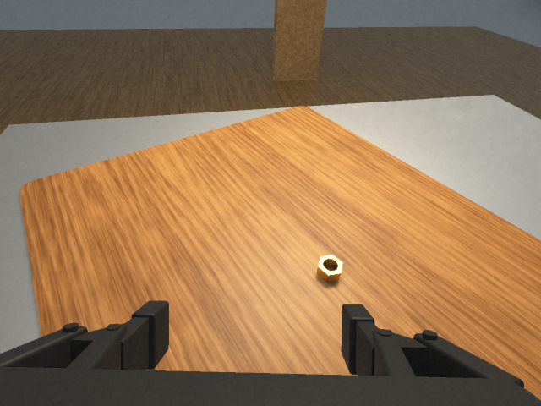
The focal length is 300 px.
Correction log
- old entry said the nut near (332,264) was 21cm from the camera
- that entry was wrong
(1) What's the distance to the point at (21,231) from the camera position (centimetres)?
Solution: 28 centimeters
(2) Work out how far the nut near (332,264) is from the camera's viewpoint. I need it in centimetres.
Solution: 25.9 centimeters
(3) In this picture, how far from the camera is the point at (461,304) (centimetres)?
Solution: 23.9 centimeters
